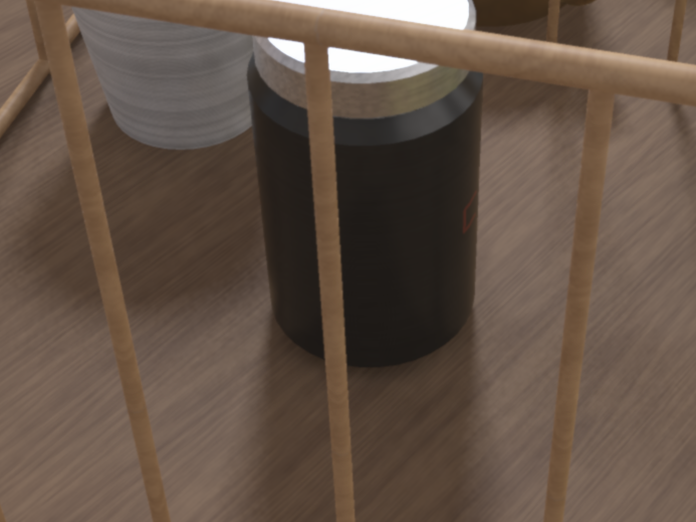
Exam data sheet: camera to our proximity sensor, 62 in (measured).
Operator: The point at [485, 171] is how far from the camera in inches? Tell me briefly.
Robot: The depth of the point at [485, 171] is 19.3 in.
